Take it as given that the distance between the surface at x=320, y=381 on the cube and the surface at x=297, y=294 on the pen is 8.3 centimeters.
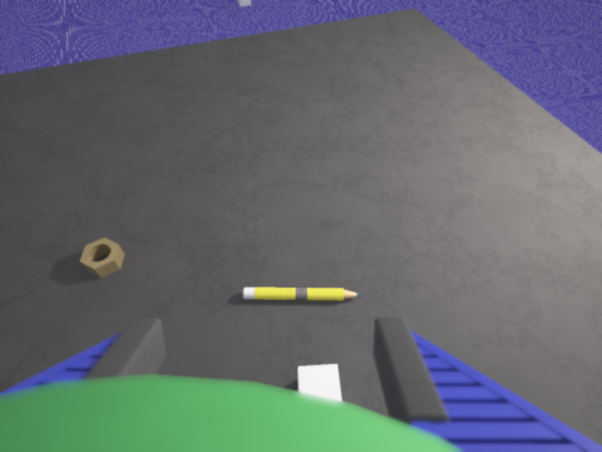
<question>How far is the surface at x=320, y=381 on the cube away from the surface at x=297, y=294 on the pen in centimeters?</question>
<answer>8.3</answer>
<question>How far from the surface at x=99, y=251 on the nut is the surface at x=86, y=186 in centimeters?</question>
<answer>10.2</answer>
